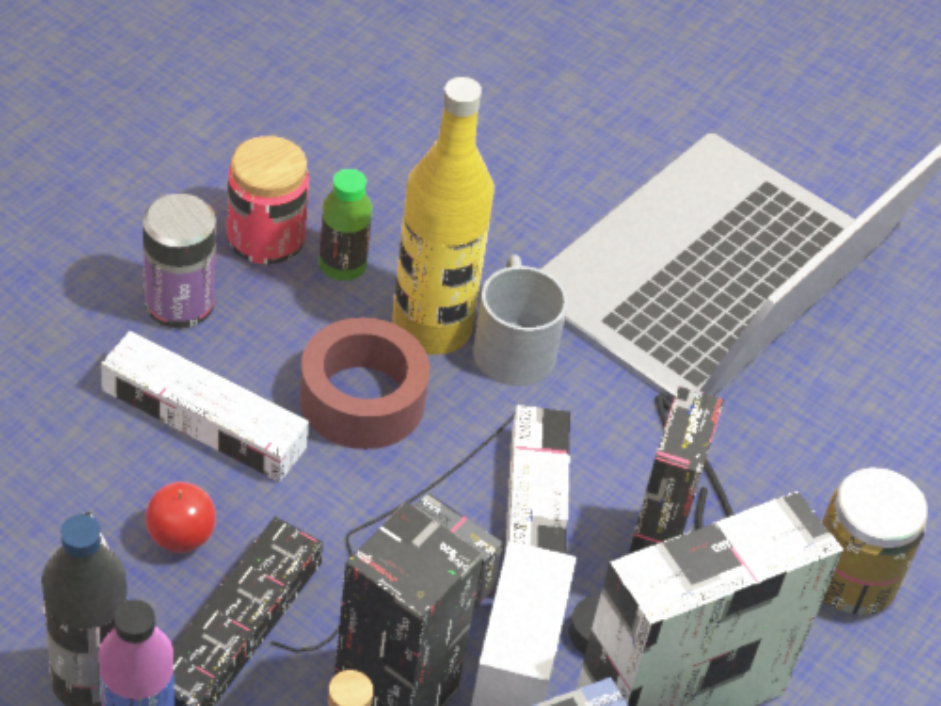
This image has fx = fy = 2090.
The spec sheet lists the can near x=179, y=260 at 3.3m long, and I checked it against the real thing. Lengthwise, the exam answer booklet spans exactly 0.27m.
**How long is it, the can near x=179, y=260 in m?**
Roughly 0.13m. The 3.3m figure must have the wrong number or unit.

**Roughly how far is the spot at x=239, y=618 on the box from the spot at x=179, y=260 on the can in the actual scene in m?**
Straight line: 0.35m.

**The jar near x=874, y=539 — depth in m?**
1.68m.

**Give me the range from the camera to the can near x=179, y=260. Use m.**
About 1.89m from the camera.

